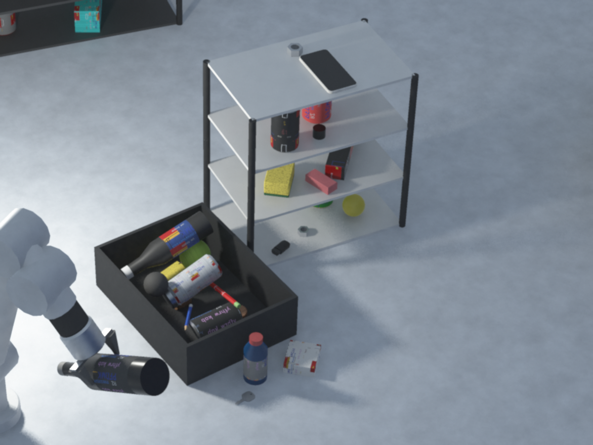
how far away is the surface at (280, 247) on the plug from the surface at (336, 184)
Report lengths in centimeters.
21 centimetres
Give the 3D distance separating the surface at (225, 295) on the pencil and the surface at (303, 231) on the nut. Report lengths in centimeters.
35 centimetres
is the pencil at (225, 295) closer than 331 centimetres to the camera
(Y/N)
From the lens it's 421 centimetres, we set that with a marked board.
N
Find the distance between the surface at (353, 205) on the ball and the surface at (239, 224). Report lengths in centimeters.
28 centimetres
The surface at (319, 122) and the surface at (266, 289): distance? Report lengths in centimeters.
42 centimetres
